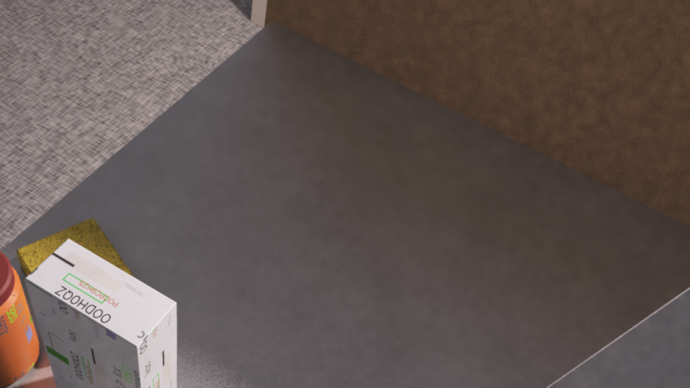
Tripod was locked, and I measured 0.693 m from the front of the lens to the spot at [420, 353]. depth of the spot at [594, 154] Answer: Around 0.879 m.
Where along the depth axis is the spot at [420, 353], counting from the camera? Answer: 0.693 m.
